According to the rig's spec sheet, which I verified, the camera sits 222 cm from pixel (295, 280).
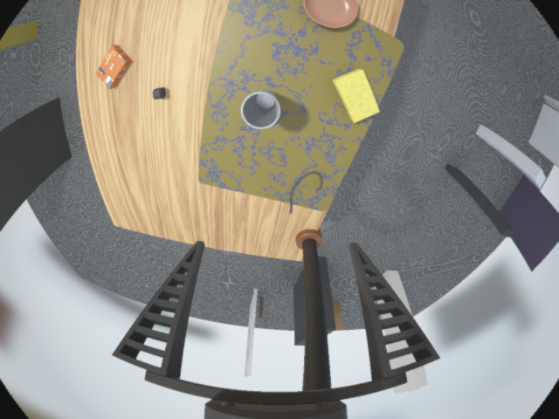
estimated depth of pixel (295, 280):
222 cm
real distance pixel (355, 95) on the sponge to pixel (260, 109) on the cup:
18 cm
